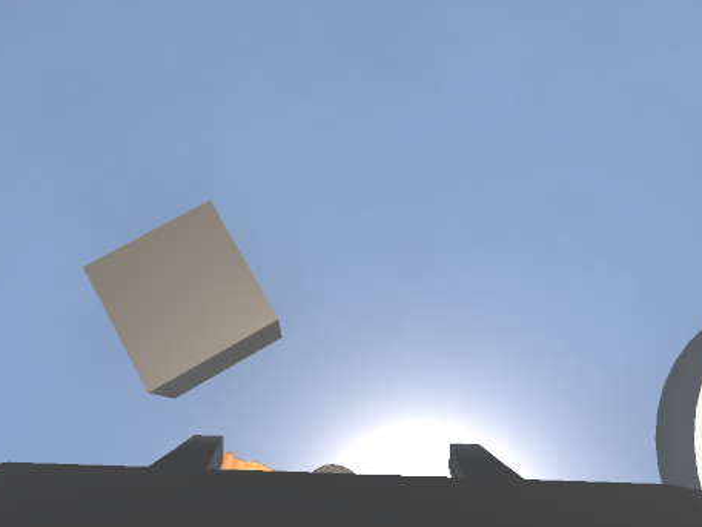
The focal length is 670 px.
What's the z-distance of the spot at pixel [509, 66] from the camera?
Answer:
Looks like 272 mm.
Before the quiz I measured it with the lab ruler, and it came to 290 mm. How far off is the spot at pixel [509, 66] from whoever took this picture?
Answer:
The depth is 290 mm.
